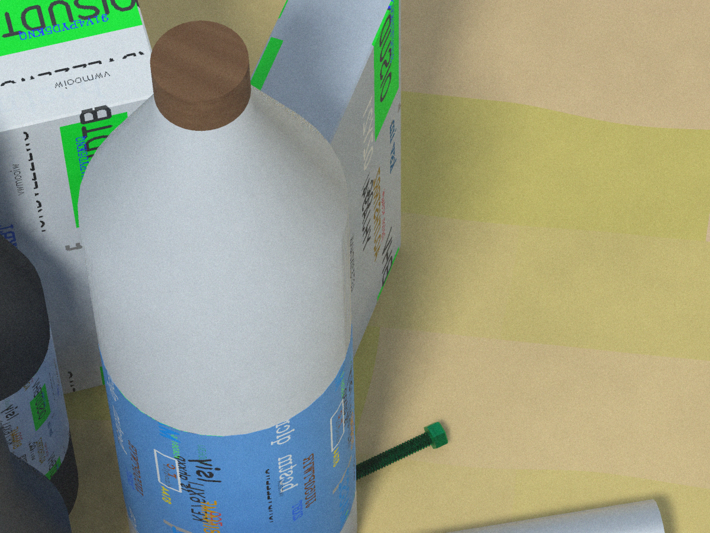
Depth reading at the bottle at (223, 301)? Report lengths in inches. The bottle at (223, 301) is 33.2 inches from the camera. 33.2
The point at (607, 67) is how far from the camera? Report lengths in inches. 44.8
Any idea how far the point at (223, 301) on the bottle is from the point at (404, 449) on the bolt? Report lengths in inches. 8.5
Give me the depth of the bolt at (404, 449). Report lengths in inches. 41.2
